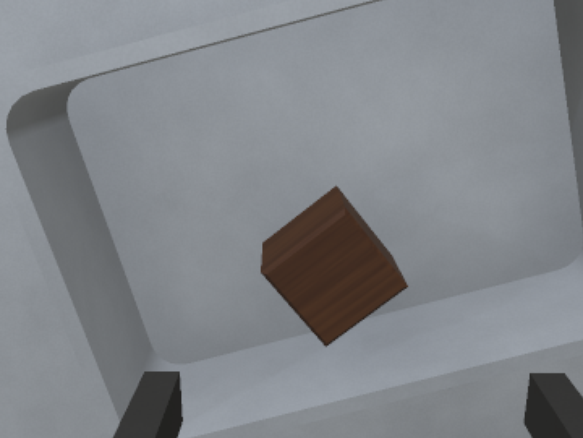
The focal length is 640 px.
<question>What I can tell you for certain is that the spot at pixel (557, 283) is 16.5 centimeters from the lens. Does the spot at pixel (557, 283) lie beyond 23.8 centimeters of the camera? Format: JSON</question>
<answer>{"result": false}</answer>
